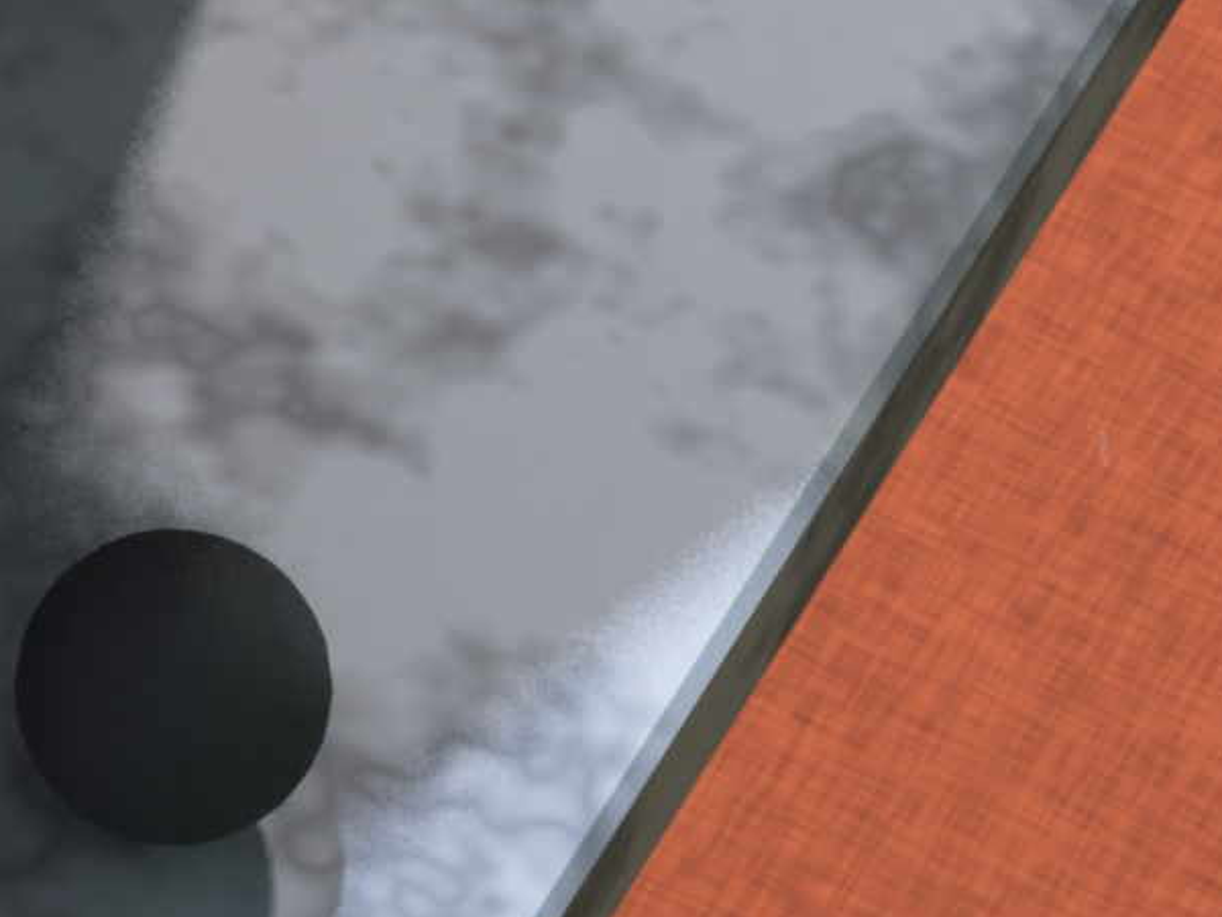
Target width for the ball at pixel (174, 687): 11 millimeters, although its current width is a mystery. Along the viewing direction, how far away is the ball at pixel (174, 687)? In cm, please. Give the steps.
Actual size ≈ 3.1 cm
Edges: (15, 687), (330, 687)
Size in pixels = 330 - 15 = 315 px
Focal length ≈ 8140 px
Distance = focal length * actual size / size in pixels = 8140 * 3.1 / 315 = 80.1 cm
